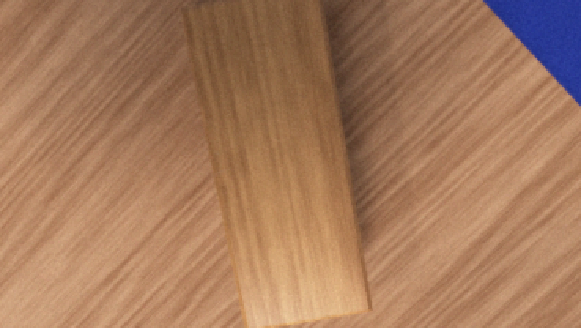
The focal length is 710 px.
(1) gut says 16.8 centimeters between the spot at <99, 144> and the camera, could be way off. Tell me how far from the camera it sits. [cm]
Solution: 20.2
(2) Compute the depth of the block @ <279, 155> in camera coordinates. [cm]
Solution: 17.4
